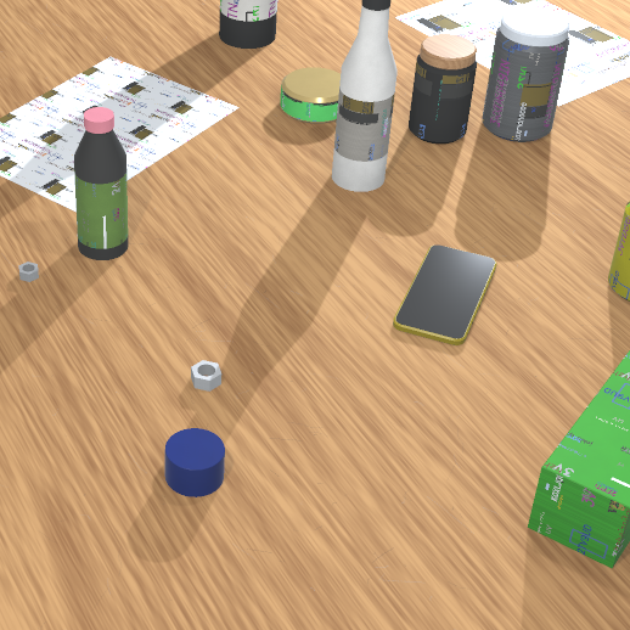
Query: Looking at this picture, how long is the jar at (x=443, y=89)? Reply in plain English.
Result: The true length of the jar at (x=443, y=89), not its pixel size, is 0.4 feet.
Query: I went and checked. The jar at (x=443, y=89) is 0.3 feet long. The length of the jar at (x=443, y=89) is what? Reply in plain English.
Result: Along its longest axis, the jar at (x=443, y=89) measures 0.3 feet.
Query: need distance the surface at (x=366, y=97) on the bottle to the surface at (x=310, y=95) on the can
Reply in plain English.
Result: A string stretched from the surface at (x=366, y=97) on the bottle to the surface at (x=310, y=95) on the can would measure 0.4 feet.
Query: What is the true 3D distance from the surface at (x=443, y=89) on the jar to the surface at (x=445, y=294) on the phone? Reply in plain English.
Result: In the real scene, the surface at (x=443, y=89) on the jar and the surface at (x=445, y=294) on the phone are separated by 0.7 feet, point to point.
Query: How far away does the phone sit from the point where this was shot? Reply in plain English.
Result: The camera is separated from the phone by 3.3 feet.
